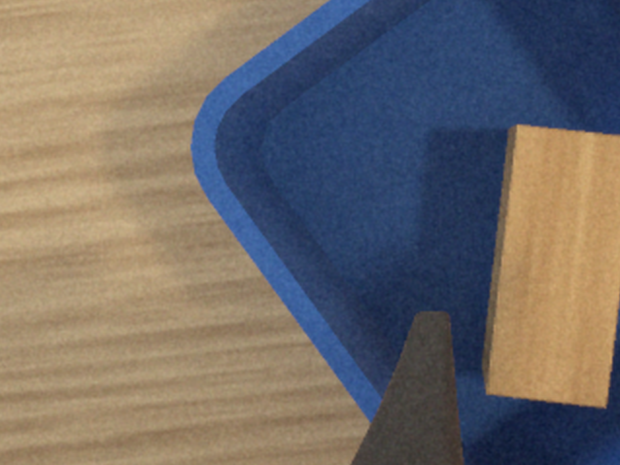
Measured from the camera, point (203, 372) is 31.9 cm away.
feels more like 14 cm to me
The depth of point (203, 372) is 31.9 cm.
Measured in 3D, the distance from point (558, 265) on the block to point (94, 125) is 13.5 cm.
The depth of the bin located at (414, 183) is 30.5 cm.
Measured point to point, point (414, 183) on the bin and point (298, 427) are 7.5 cm apart.
